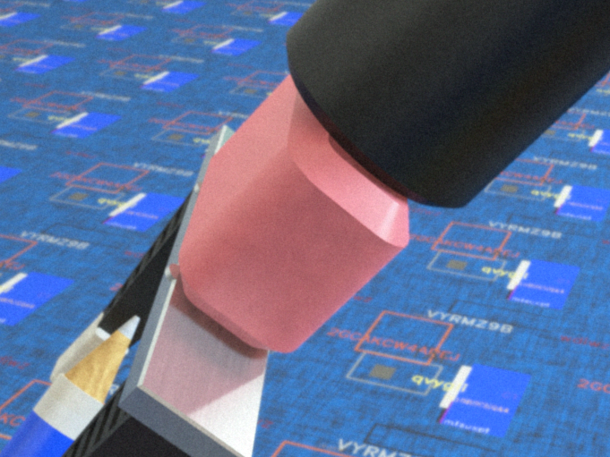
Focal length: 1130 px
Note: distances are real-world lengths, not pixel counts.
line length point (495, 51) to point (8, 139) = 141.9 cm
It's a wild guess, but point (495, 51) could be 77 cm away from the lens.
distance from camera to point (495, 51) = 17.6 cm
